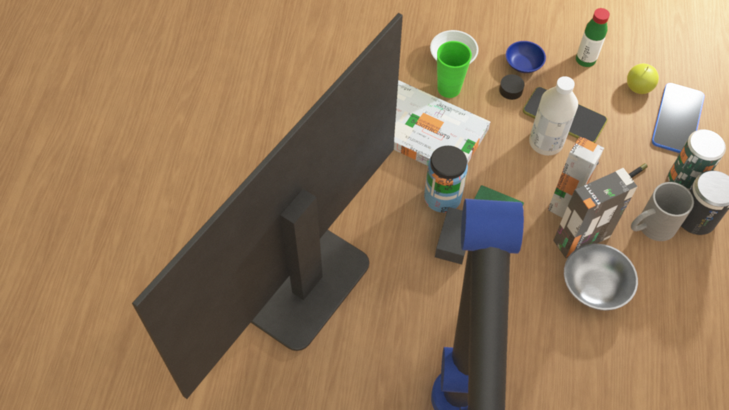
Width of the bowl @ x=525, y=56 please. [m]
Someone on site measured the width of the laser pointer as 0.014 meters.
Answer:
0.08 meters
